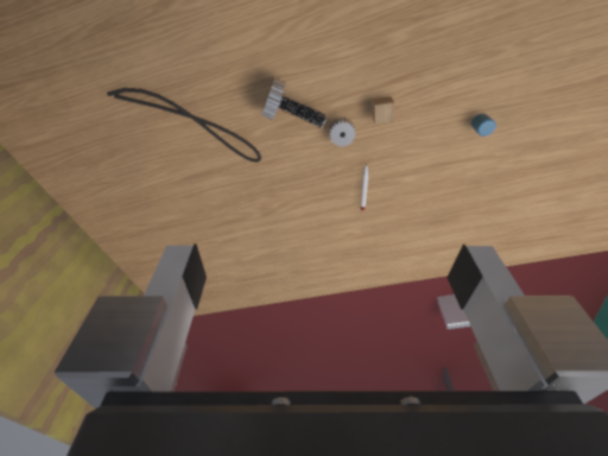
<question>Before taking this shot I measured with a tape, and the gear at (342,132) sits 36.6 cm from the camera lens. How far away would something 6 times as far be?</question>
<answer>219.6 cm</answer>
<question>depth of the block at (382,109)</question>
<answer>32.9 cm</answer>
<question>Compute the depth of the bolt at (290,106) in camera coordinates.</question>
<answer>32.5 cm</answer>
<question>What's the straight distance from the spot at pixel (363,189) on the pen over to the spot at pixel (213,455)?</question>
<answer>37.5 cm</answer>
